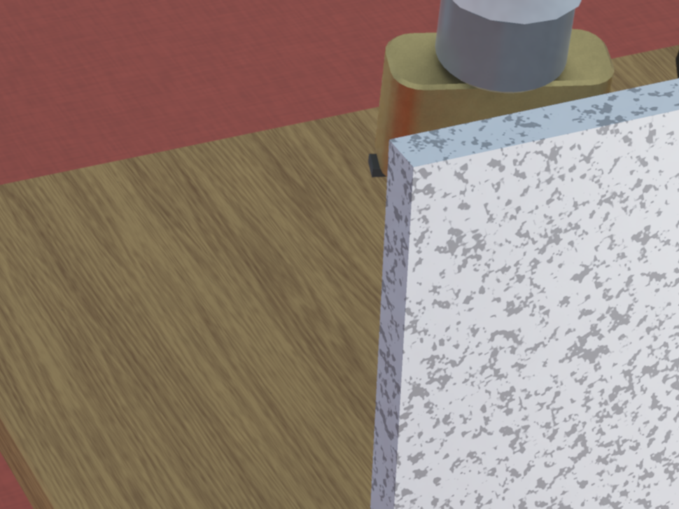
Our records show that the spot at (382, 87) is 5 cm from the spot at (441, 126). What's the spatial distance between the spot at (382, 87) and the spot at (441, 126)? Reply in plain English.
5 cm, going by the figure you gave.

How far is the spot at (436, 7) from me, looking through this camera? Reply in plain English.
457 cm from the camera.

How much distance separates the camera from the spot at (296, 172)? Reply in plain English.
Depth: 252 cm.

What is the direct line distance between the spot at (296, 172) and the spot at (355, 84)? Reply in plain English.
I get 186 cm.

